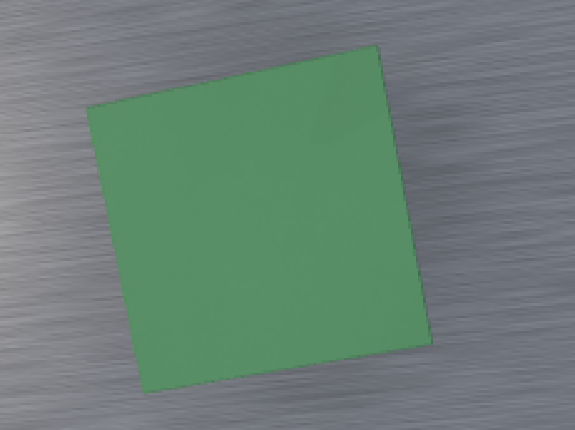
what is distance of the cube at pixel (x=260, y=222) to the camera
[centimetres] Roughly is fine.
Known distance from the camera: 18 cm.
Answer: 18 cm
